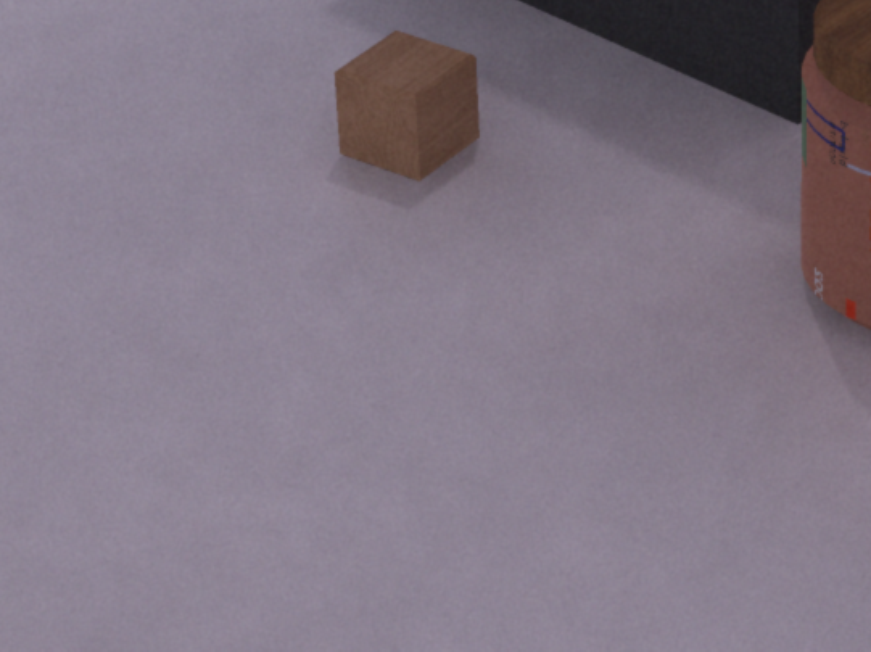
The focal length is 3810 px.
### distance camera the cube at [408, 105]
1.27 metres or so.

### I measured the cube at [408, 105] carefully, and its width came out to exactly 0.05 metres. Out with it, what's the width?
0.05 metres

